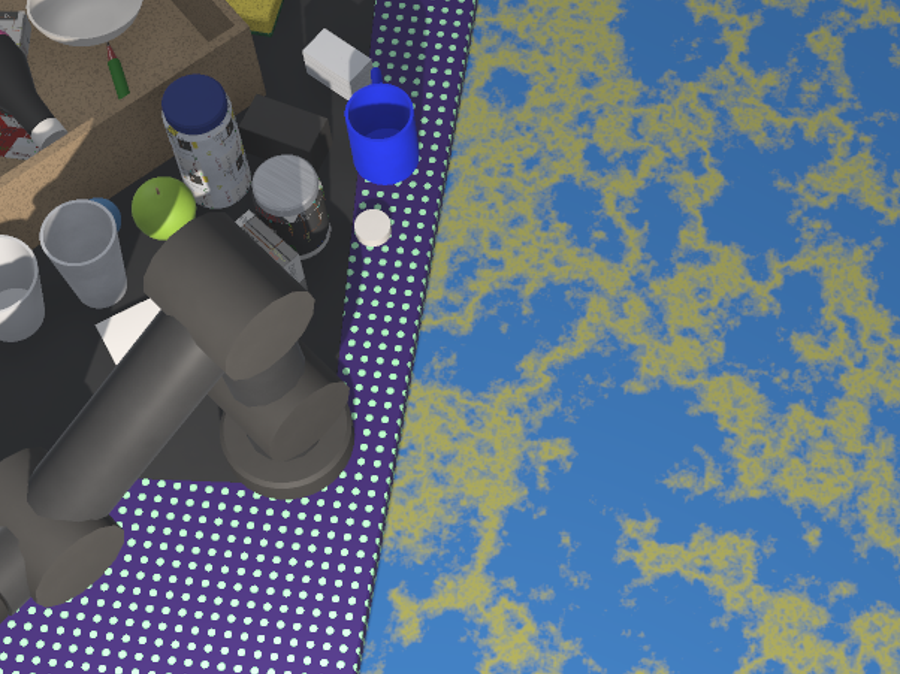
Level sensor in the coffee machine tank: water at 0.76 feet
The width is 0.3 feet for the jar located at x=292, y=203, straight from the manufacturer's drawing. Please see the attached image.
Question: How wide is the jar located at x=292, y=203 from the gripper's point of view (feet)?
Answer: 0.3

